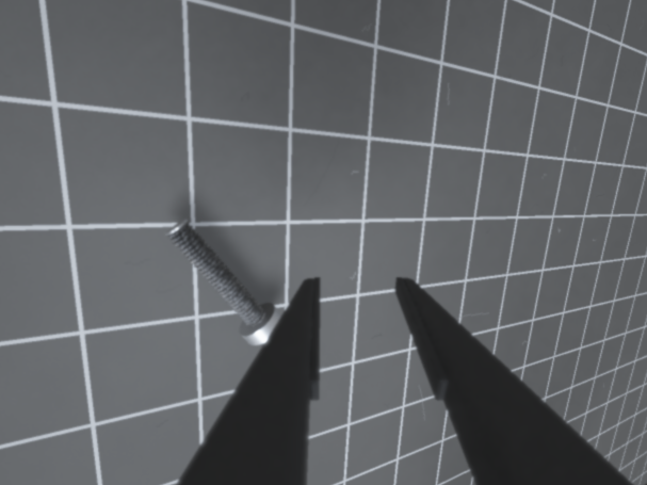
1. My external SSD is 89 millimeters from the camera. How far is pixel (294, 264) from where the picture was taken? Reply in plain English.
Roughly 124 millimeters from the viewpoint.
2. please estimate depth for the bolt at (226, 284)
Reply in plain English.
Estimated at 103 millimeters.
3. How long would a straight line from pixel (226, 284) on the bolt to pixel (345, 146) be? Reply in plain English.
68 millimeters
